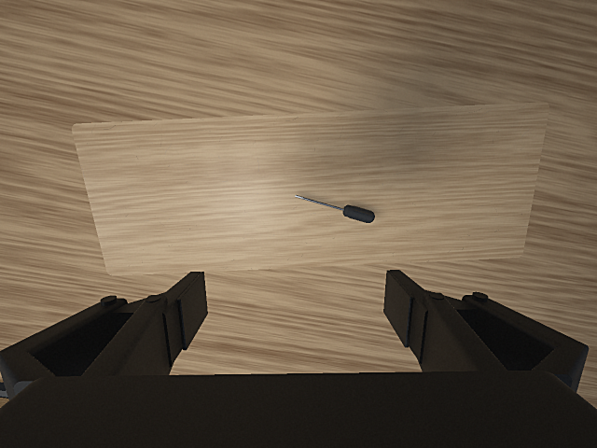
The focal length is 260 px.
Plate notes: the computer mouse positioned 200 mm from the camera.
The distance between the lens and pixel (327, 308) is 377 mm.
